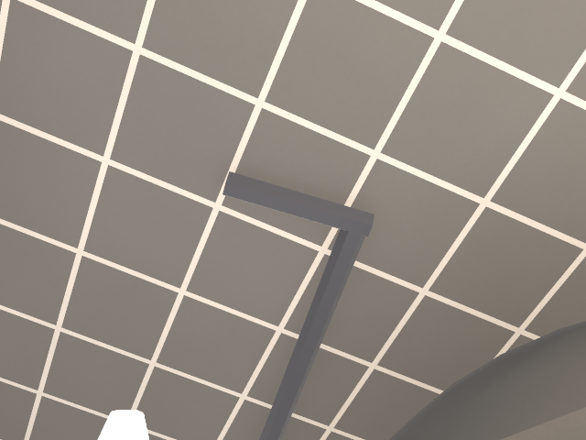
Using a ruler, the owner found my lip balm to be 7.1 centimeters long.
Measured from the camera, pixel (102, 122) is 11.8 centimeters away.
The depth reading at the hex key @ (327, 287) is 12.7 centimeters.
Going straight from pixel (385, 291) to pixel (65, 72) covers 8.3 centimeters.
